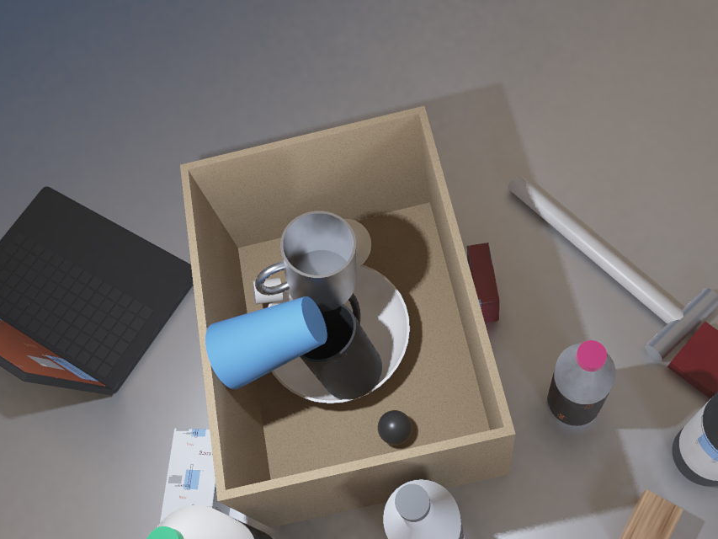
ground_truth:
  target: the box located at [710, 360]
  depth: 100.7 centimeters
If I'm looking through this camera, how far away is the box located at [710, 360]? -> 100.7 centimeters.
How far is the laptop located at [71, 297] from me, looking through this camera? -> 118.3 centimeters.
